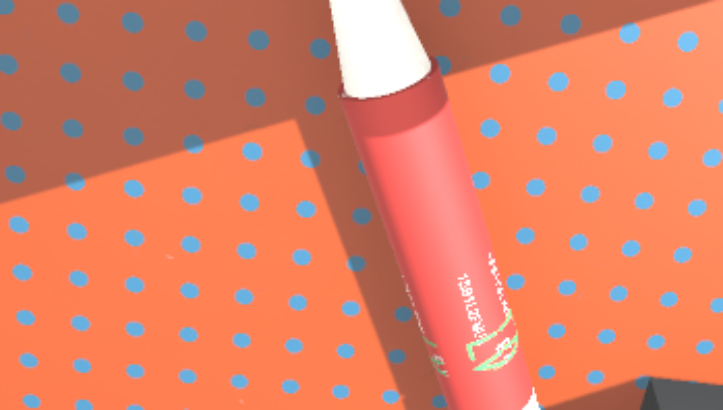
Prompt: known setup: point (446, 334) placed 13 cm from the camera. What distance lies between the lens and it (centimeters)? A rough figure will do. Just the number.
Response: 13

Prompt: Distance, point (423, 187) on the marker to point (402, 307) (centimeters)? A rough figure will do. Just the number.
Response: 3

